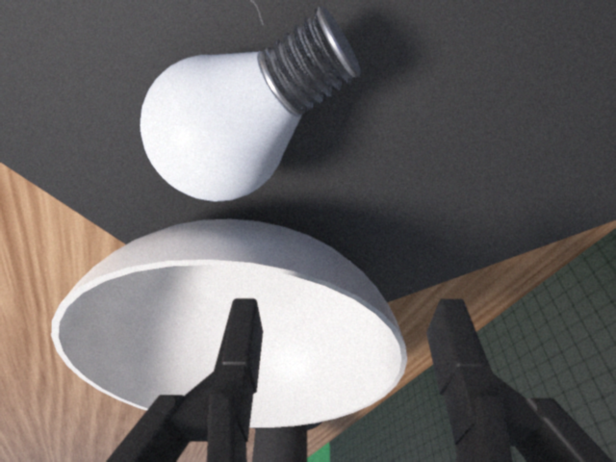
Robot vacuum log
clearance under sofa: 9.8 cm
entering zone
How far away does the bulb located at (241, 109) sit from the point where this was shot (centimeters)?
12.8 centimeters
